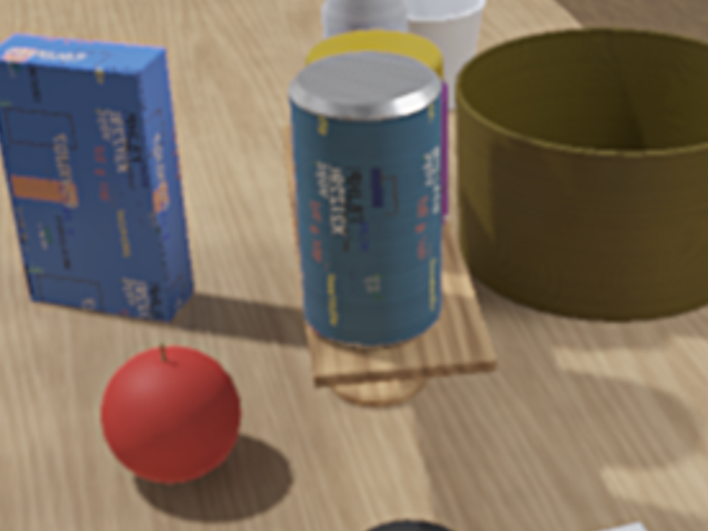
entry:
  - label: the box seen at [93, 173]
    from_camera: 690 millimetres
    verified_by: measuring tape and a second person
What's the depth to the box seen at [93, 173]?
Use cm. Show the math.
Distance from the camera: about 69.0 cm (your figure)
No estimate is needed, so the answer is 69.0 cm.
